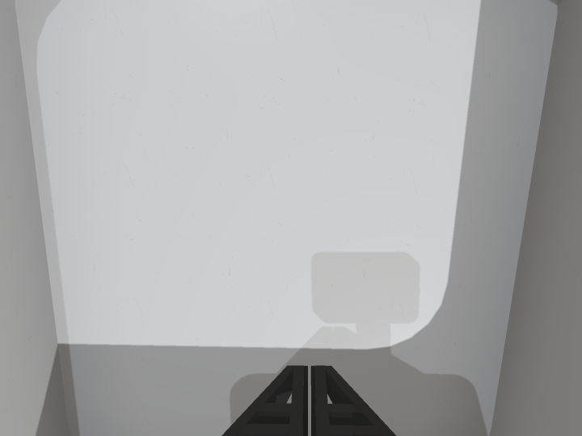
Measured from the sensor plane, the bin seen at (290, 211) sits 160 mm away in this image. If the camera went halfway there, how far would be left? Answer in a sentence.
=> It works out to 80 mm.
